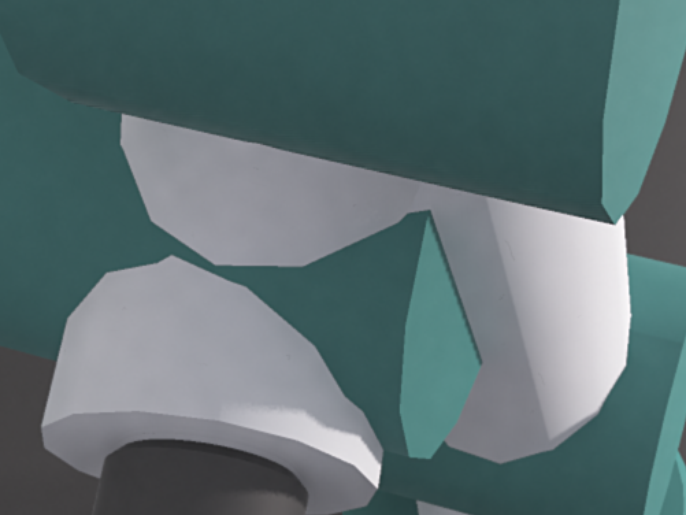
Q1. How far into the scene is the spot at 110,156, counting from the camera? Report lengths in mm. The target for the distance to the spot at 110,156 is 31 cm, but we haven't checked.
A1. 364 millimeters.

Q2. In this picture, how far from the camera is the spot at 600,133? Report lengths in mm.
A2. 255 millimeters.

